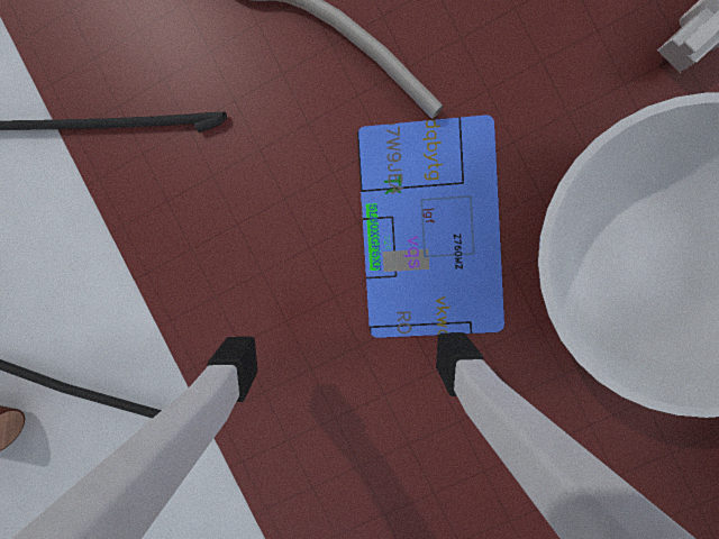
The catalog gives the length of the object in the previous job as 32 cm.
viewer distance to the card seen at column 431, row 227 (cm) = 13.3
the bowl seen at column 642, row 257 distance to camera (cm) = 12.4
